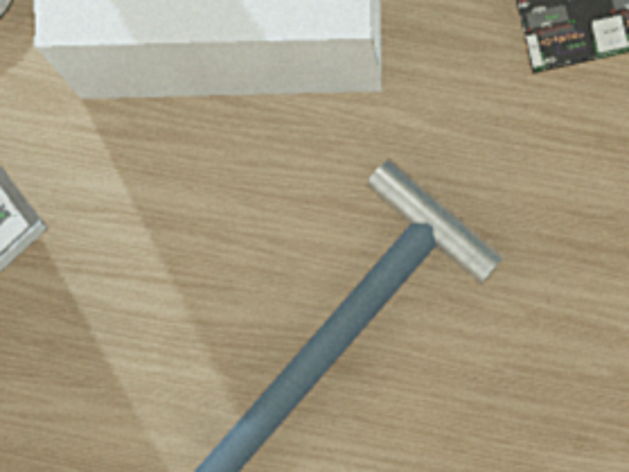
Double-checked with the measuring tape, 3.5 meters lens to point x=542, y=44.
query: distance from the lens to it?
3.5 meters
